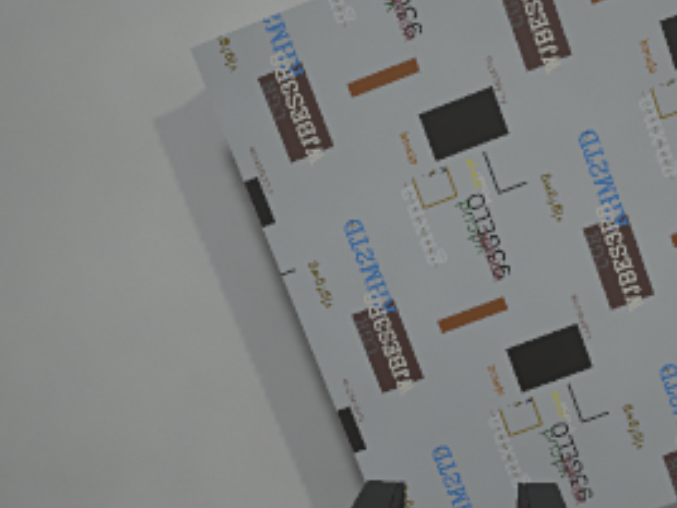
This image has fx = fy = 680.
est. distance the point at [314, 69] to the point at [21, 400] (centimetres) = 13
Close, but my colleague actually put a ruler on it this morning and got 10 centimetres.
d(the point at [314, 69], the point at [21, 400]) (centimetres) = 10
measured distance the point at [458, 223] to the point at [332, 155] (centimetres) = 3
